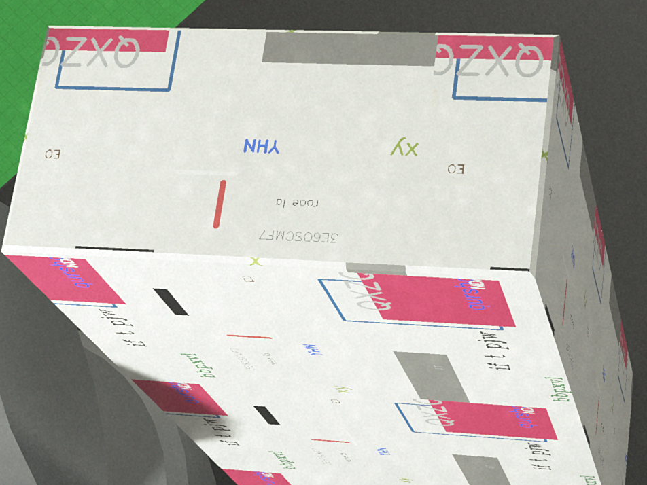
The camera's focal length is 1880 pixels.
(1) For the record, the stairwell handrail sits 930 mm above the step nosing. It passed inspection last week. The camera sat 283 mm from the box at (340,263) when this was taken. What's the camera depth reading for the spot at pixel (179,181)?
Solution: That's 294 mm.
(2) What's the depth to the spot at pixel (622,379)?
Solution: The depth is 419 mm.
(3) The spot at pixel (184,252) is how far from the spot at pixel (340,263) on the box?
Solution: 25 mm
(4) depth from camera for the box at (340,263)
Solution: Depth: 283 mm.
